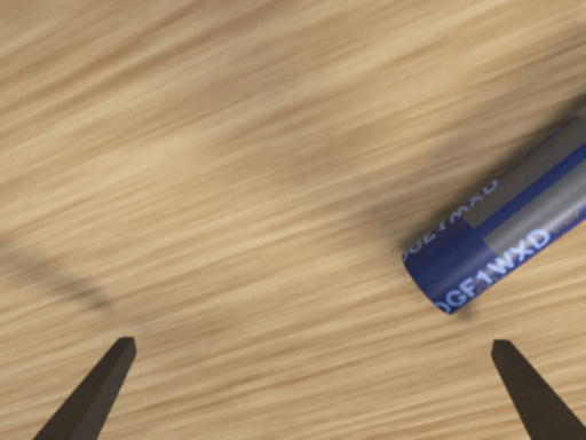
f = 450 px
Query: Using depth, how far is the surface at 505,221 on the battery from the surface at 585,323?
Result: 6.2 cm
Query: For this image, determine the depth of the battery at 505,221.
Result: 10.7 cm
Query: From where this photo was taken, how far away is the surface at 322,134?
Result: 12 cm
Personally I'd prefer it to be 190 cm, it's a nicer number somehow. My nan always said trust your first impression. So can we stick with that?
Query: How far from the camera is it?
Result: 12 cm
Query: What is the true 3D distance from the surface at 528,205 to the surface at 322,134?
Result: 5.3 cm
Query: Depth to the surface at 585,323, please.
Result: 14.1 cm
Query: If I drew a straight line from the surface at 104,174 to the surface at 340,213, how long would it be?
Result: 6.8 cm
